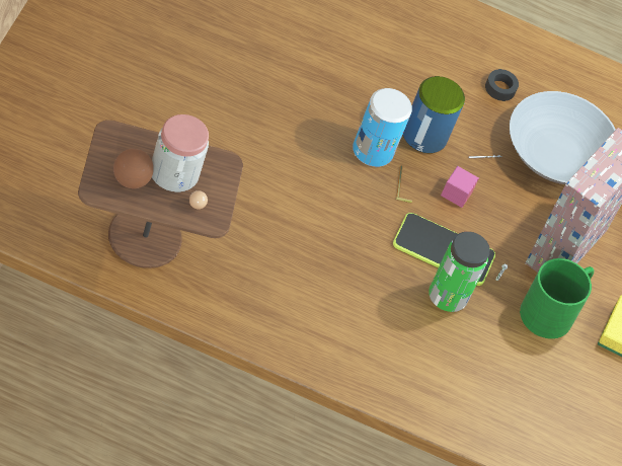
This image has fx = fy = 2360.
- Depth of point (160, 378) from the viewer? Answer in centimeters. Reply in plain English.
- I'd say 450 cm.
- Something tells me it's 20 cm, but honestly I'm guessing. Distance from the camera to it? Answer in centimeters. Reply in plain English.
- Roughly 450 cm from the viewpoint.
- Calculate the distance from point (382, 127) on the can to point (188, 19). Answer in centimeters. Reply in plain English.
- Roughly 39 cm in a straight line.
